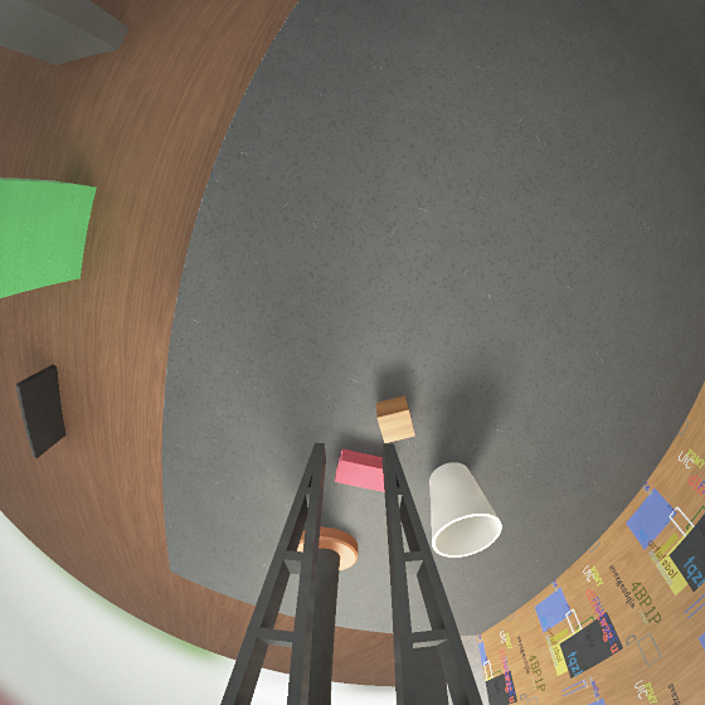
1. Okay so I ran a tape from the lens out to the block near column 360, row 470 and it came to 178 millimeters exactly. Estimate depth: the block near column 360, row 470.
According to the information above, 178 millimeters.
